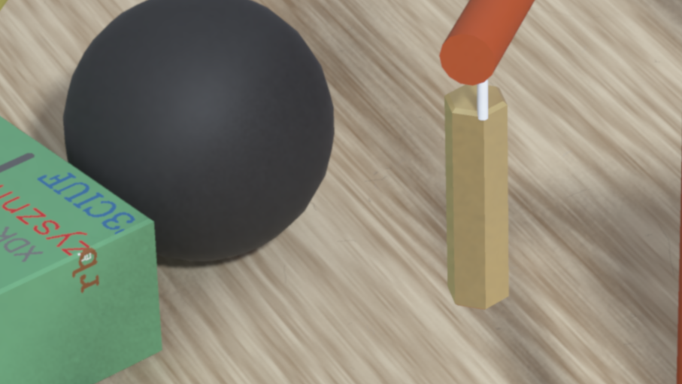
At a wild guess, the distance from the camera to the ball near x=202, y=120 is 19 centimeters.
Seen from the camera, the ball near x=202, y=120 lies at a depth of 91.6 centimeters.
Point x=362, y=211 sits 97.6 centimeters from the camera.
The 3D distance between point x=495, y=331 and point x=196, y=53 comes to 9.8 centimeters.
